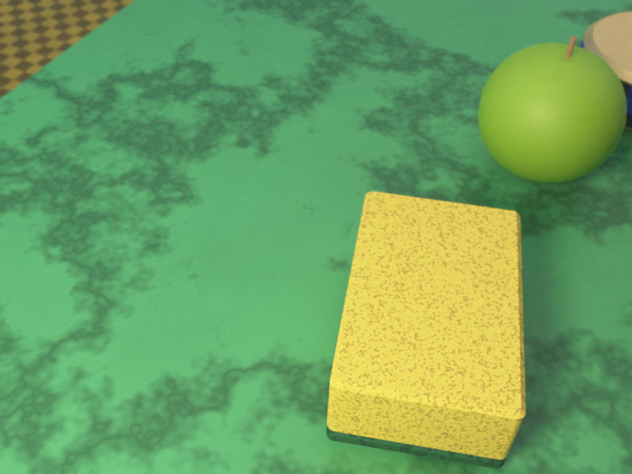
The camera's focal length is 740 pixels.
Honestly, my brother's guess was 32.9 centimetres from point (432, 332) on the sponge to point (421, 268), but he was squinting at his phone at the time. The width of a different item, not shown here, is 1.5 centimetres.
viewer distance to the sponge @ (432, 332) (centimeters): 26.8
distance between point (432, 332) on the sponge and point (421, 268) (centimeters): 3.1
